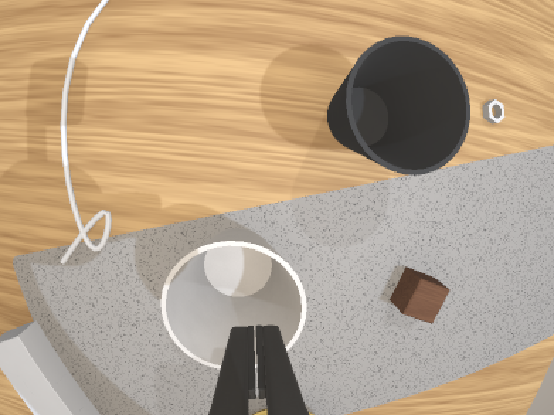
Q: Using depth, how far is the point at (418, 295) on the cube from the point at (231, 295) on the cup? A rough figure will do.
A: Straight line: 16cm.
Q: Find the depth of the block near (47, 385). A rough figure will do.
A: About 26cm from the camera.
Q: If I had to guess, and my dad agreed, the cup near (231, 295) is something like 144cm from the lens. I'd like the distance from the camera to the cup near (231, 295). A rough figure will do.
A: I'd say 29cm.
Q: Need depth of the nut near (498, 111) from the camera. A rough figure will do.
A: Close to 28cm.
